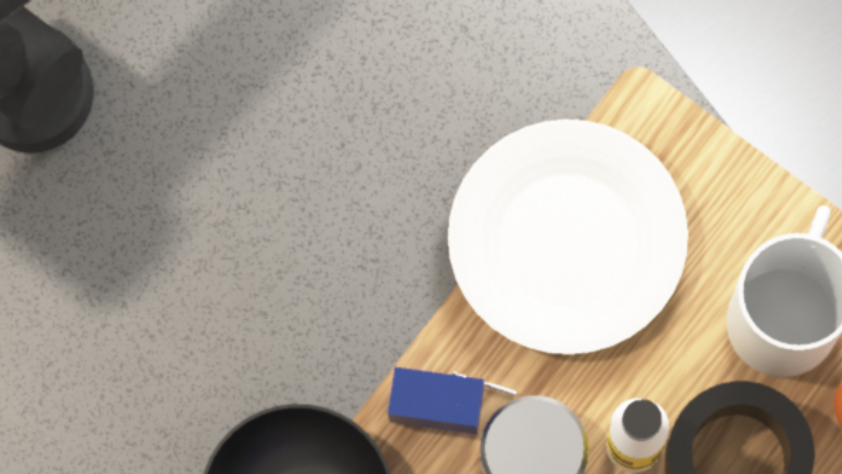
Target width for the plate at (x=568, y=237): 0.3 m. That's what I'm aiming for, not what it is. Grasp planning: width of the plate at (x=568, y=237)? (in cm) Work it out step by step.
Depth ≈ 204.0 cm
Edges: (484, 319), (650, 153)
Apparent size = √((650 − 484)² + (319 − 153)²) = 235 px
Focal length ≈ 2570 px
Physical size = depth × apparent size ÷ focal length = 204.0 × 235 ÷ 2570 = 18.7 cm
